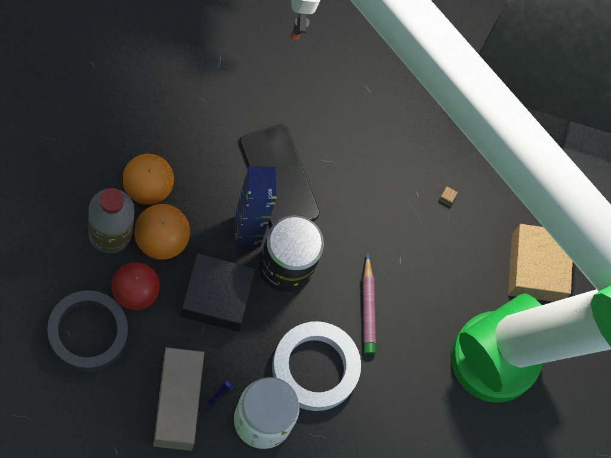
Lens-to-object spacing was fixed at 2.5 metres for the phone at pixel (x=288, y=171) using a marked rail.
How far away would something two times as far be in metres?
5 metres
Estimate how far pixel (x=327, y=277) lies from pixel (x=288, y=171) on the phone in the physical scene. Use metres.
~0.17 metres
